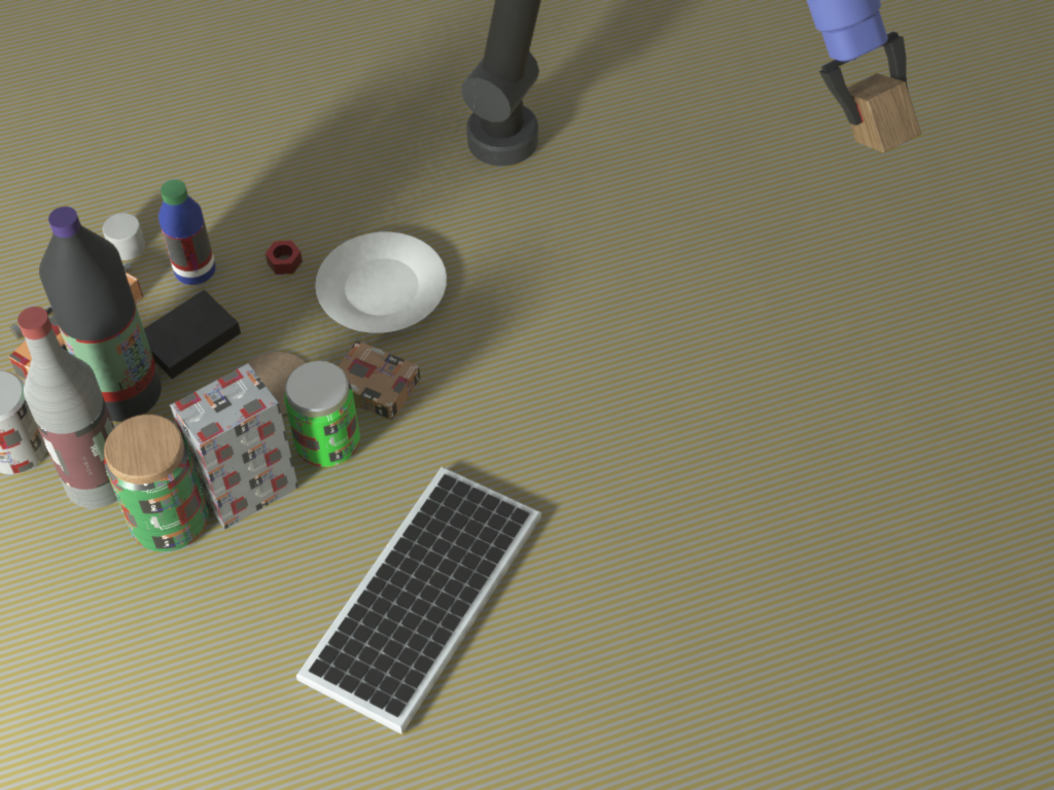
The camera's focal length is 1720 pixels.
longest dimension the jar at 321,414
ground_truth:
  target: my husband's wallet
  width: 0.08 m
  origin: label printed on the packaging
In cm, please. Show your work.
Depth ≈ 194.3 cm
Edge pixels: (310, 362), (334, 465)
Size in pixels = √((334 − 310)² + (465 − 362)²) = 106 px
True size = depth × size in pixels / focal length = 194.3 × 106 / 1720 = 12.0 cm
